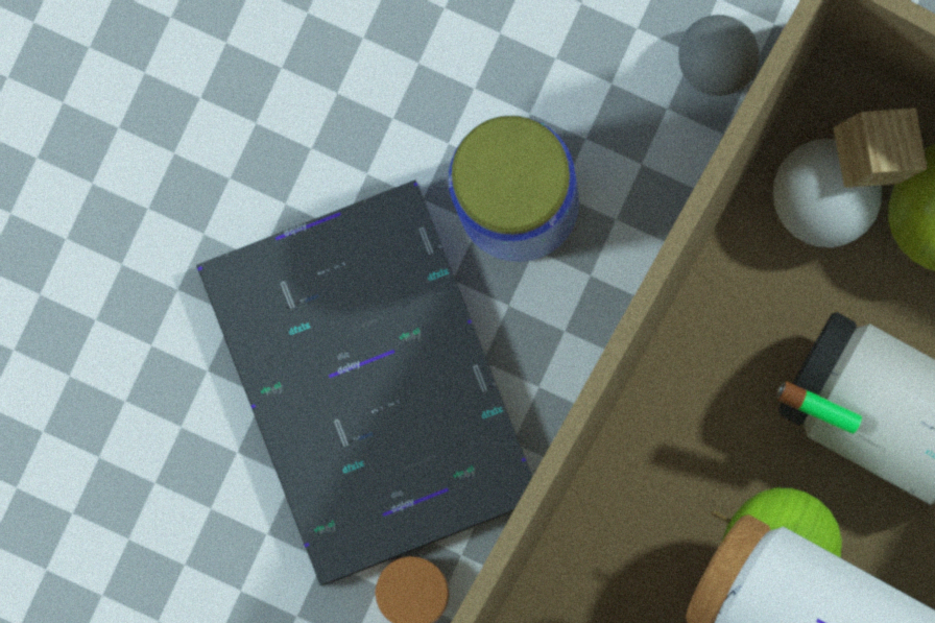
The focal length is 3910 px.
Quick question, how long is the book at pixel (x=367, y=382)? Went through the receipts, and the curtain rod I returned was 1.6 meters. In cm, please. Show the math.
Distance from the camera ≈ 205.3 cm
Opposite edges: (306, 223), (430, 542)
Size in the image = √((430 − 306)² + (542 − 223)²) = 342 px
Real size = distance from the camera × size in the image ÷ focal length = 205.3 × 342 ÷ 3910 = 18.0 cm
